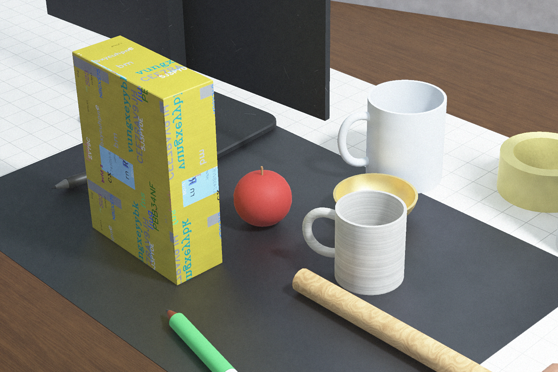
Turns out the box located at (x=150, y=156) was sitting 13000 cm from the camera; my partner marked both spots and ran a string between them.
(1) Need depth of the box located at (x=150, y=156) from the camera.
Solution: I think there's been a mix-up: it looks like 113.5 cm, not 13000 cm.
